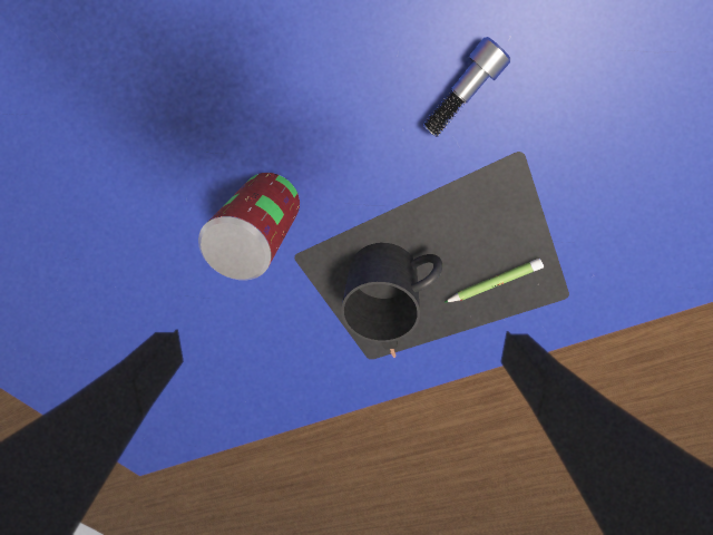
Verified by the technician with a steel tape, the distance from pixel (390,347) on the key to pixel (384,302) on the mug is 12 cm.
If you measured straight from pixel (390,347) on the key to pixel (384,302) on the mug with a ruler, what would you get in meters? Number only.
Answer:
0.12
